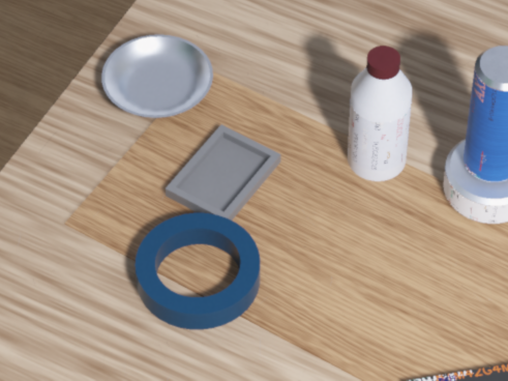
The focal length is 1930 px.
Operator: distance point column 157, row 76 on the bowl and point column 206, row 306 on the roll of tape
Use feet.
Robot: 1
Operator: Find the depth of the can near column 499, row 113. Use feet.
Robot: 5.5
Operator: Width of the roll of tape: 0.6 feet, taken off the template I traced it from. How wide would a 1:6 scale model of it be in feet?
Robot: 0.1
